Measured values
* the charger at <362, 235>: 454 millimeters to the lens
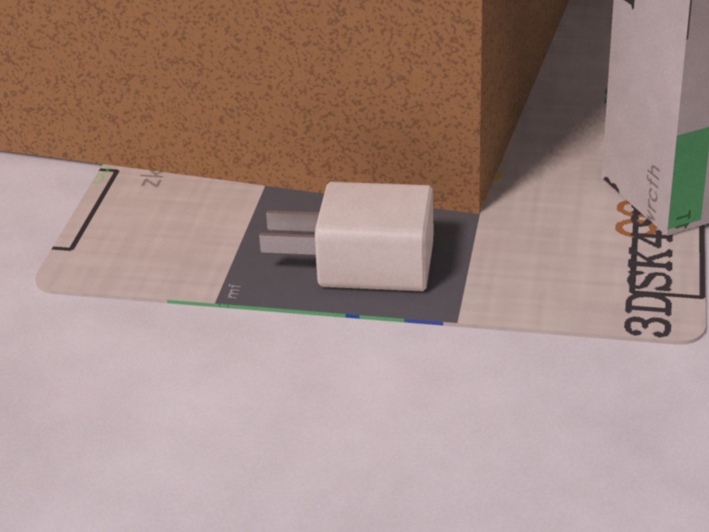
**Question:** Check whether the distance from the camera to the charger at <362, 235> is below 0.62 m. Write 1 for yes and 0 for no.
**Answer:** 1

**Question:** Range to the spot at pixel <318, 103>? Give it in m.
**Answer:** The depth is 0.494 m.

